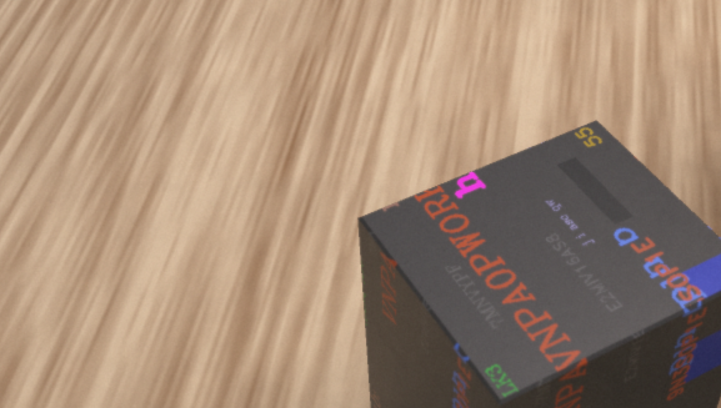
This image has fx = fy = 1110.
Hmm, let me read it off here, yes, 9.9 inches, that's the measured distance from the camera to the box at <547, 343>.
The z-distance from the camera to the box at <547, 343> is 9.9 inches.
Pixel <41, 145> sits 19.2 inches from the camera.
